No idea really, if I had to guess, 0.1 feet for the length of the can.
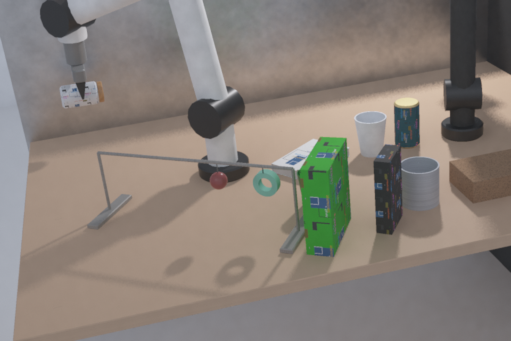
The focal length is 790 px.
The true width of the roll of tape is 0.2 feet.
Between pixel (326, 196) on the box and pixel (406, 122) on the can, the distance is 1.8 feet.
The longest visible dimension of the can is 0.4 feet.
